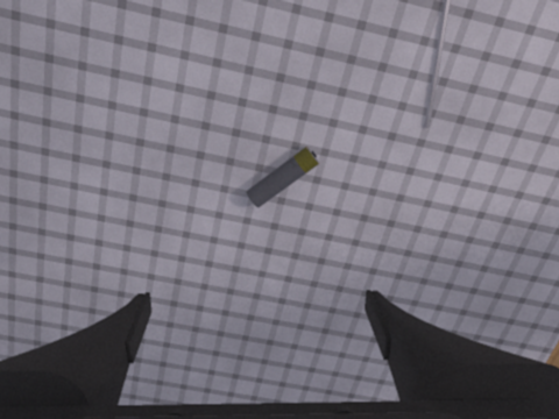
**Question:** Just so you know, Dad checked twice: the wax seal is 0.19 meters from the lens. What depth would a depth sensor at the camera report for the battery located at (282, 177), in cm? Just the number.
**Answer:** 29

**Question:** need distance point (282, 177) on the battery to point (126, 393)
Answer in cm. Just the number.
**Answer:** 23.2

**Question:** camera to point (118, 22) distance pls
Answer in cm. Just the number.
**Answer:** 26.3

